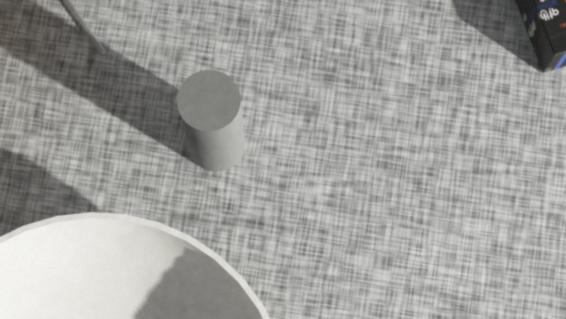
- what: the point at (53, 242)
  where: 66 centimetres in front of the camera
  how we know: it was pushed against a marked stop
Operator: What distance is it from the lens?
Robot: 66 centimetres.
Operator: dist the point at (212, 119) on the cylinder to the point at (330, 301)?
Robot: 12.8 centimetres.
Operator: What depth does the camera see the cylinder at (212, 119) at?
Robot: 62.4 centimetres.
